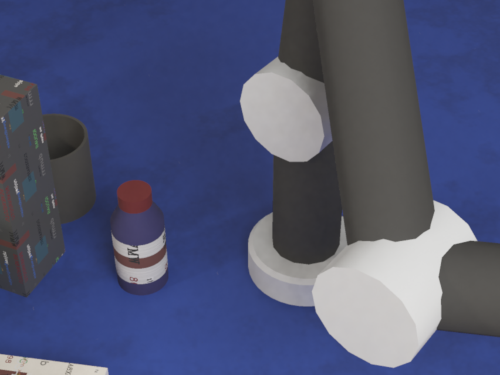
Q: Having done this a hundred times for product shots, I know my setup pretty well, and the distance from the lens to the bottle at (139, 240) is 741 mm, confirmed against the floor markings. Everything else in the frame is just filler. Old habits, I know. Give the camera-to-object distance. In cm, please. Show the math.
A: Distance = 74.1 cm (as stated)
There's nothing to calculate: the depth is 74.1 cm.
